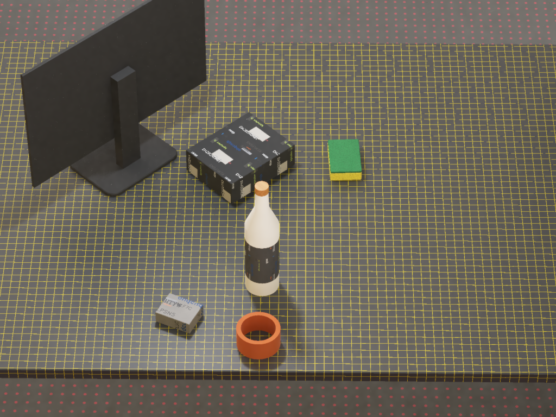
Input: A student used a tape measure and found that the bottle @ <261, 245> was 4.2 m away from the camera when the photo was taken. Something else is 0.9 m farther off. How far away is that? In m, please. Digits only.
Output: 5.1
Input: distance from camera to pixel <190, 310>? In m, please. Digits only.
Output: 4.23
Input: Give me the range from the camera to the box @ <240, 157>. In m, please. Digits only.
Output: 4.51
